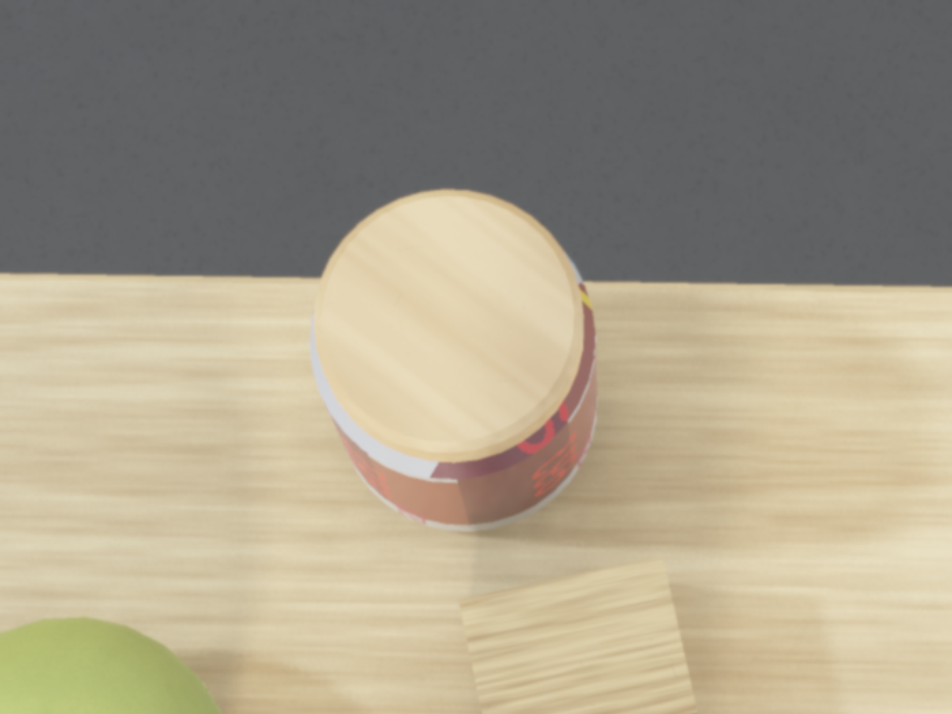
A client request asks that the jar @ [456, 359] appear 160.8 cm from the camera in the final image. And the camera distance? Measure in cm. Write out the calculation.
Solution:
Physical span ≈ 6.3 cm
Edges: (312, 364), (595, 356)
Span in pixels = √((595 − 312)² + (364 − 356)²) = 283 px
Focal length ≈ 3030 px
Depth = focal length × physical span / span in pixels = 3030 × 6.3 / 283 = 67.5 cm
